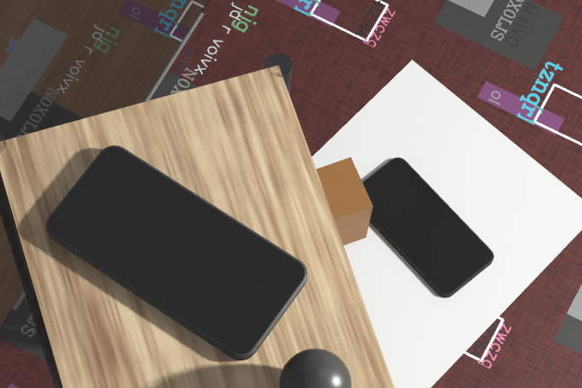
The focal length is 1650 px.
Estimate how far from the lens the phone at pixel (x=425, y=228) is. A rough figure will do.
170 cm
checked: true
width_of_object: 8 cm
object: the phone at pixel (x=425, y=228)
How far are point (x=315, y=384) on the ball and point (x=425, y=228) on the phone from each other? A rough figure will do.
85 cm
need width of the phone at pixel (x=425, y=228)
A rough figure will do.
8 cm
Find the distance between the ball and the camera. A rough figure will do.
104 cm
